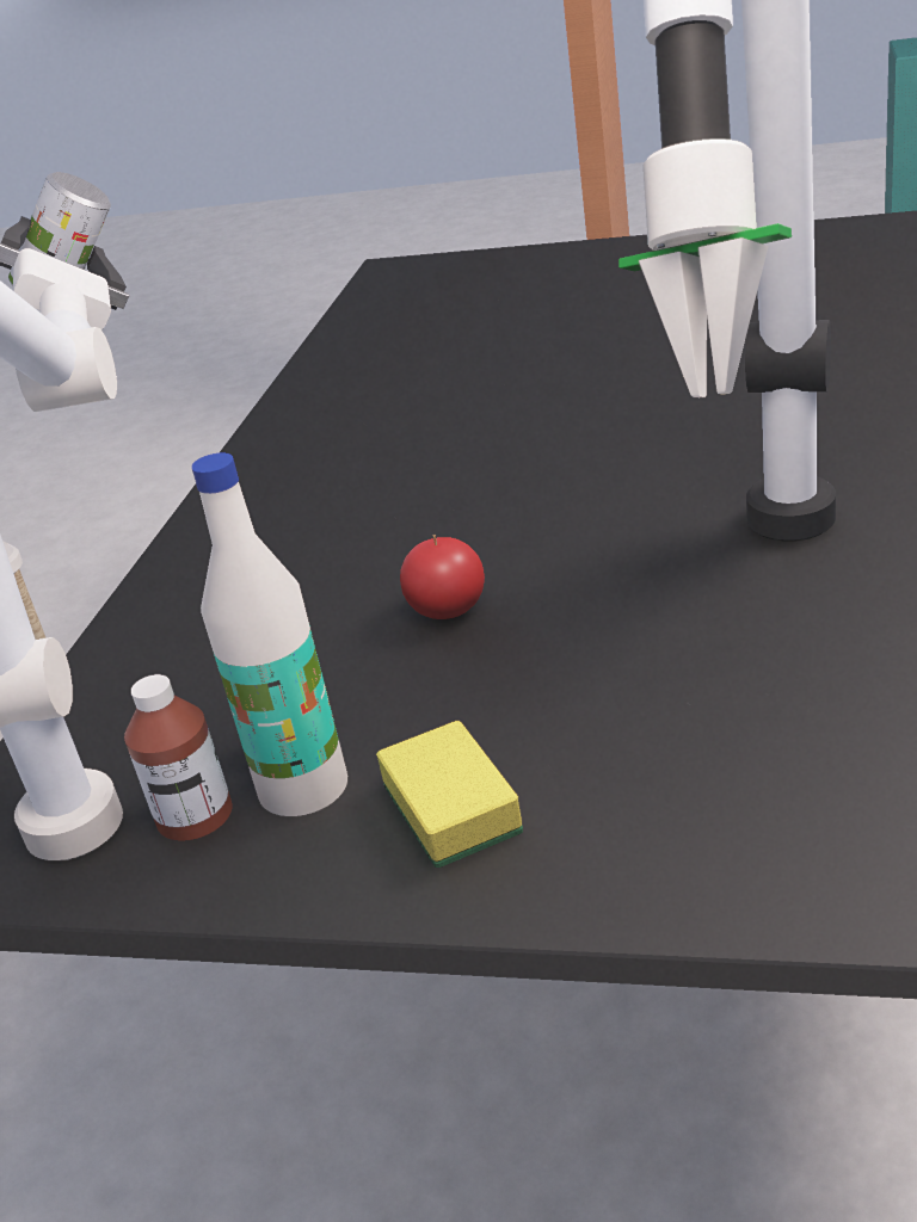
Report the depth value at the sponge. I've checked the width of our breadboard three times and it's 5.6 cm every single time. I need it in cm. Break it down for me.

Actual size ≈ 8.0 cm
Edge pixels: (402, 812), (498, 772)
Size in pixels = √((498 − 402)² + (812 − 772)²) = 104 px
Focal length ≈ 1290 px
Depth = focal length × actual size / size in pixels = 1290 × 8.0 / 104 = 99.2 cm
